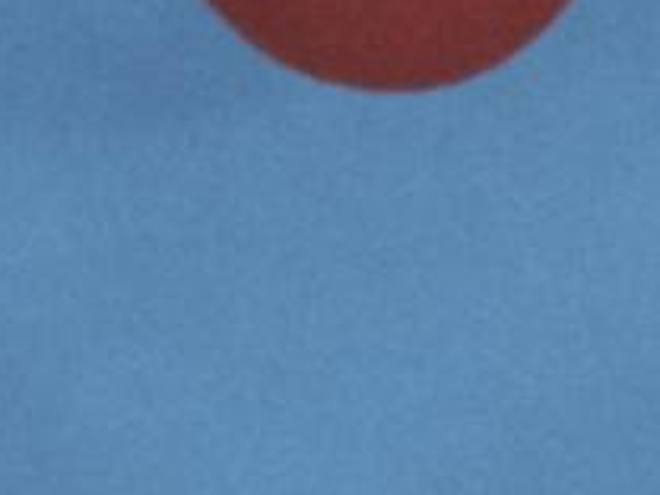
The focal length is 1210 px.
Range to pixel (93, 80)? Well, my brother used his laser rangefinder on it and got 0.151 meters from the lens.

0.151 meters.

